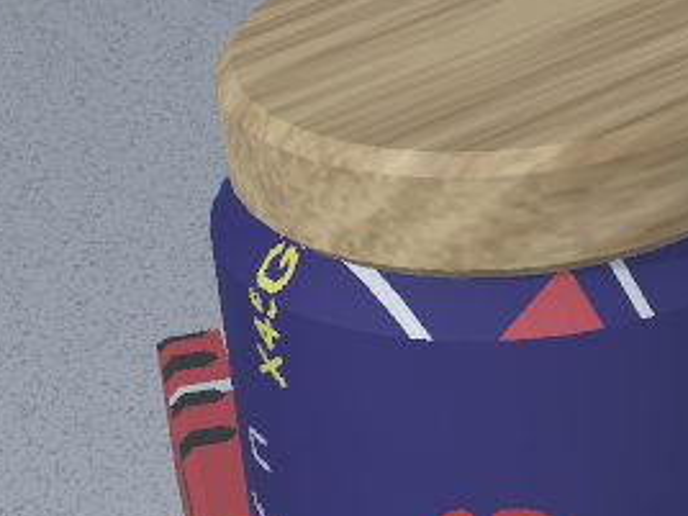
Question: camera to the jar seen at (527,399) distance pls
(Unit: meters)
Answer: The jar seen at (527,399) sits about 0.399 m away.

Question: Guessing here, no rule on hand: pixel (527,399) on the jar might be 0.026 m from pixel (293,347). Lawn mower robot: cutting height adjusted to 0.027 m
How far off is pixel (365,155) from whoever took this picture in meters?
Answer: Pixel (365,155) sits about 0.395 m away.

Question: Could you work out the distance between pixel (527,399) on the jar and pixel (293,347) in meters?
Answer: Somewhere around 0.028 m.

